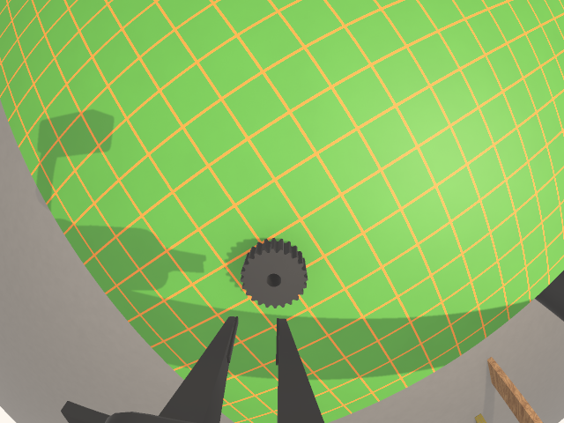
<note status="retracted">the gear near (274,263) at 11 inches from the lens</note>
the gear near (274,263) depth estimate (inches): 7.5
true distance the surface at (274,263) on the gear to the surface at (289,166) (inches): 2.6
